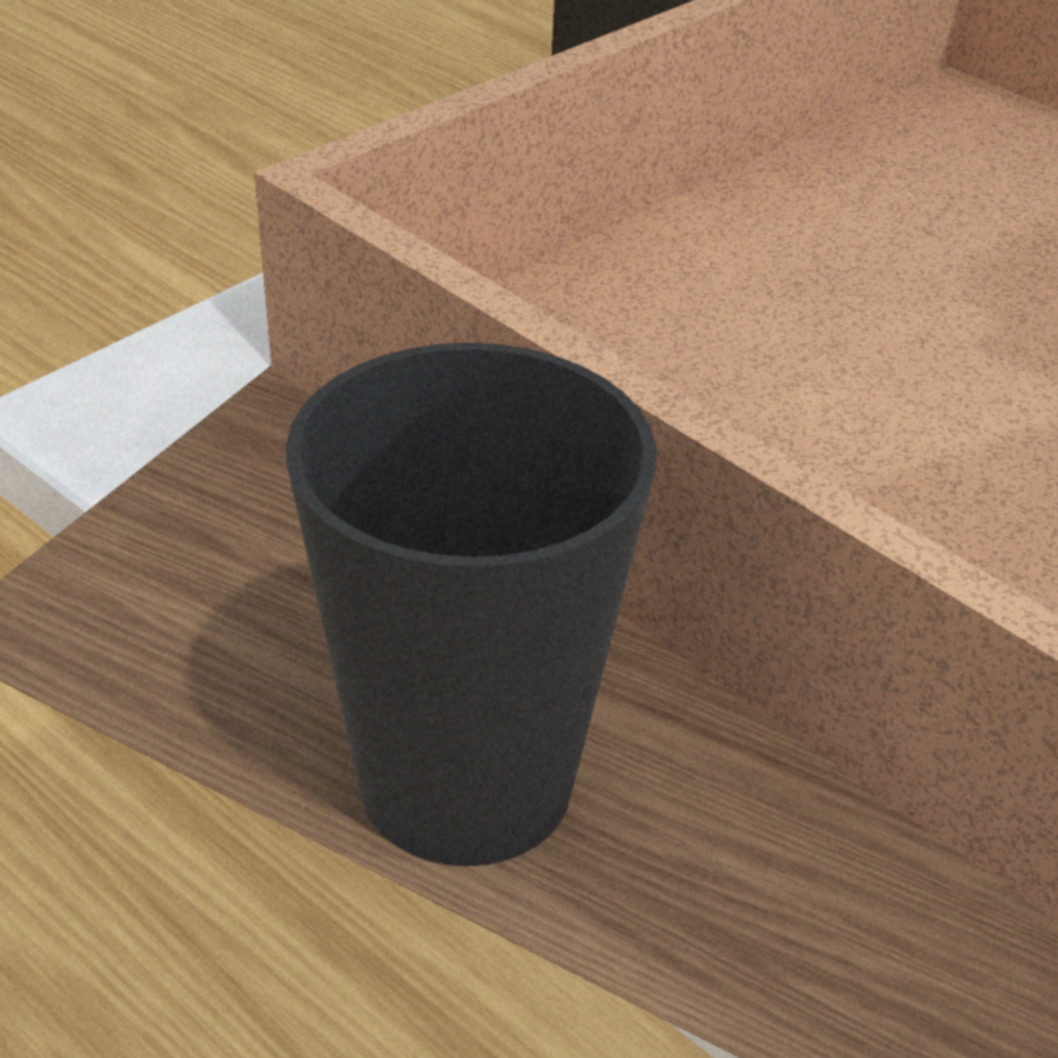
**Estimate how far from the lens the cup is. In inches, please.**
13.6 inches.

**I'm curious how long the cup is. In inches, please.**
Approximately 5 inches.

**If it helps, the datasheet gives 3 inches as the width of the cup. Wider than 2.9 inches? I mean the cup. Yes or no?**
Yes

